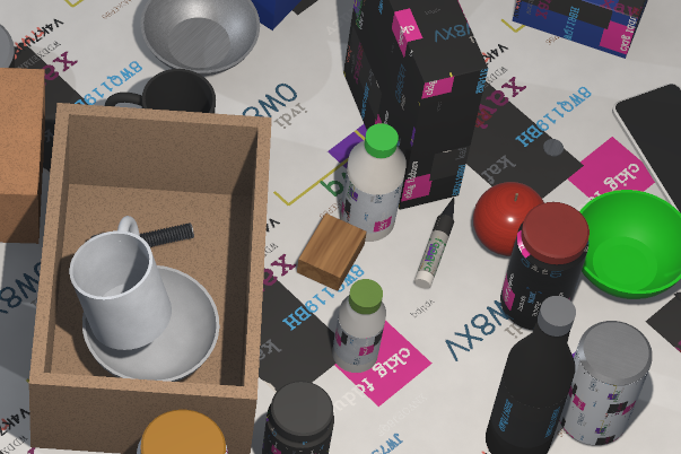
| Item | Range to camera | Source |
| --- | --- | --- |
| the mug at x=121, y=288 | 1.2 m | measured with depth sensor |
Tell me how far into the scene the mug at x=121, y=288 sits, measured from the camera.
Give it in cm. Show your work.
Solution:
Depth = 120.0 cm (your figure)
There's nothing to calculate: the depth is 120.0 cm.
